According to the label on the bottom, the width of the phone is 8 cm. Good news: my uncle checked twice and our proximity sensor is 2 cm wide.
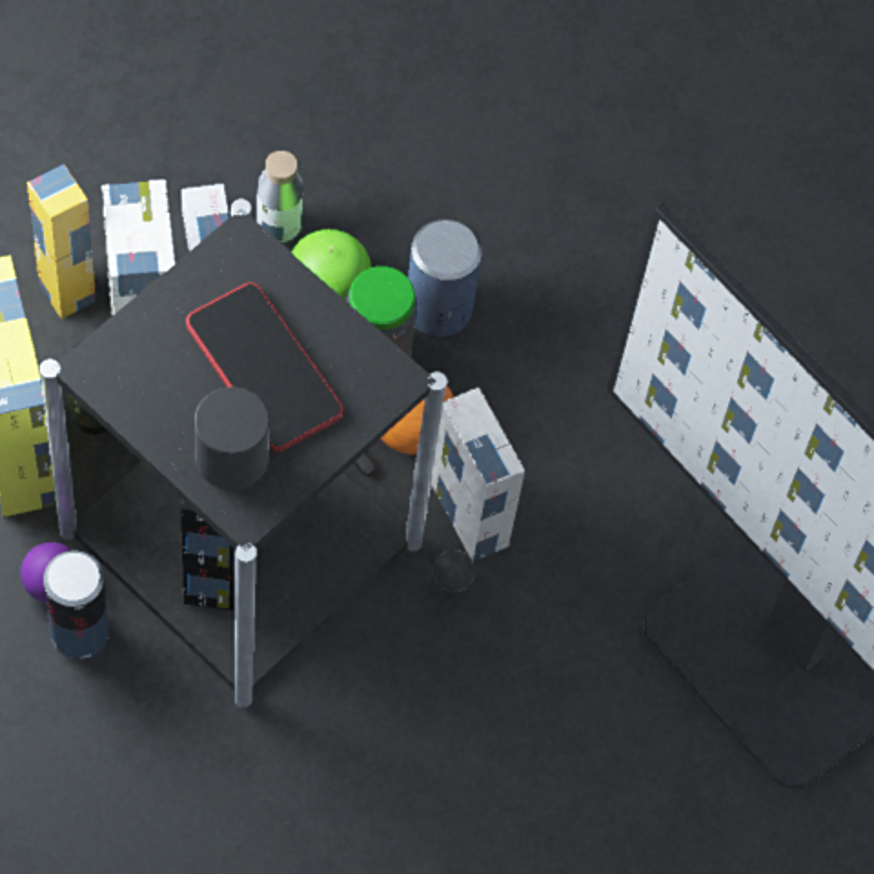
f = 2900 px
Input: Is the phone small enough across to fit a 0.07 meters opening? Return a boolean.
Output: False
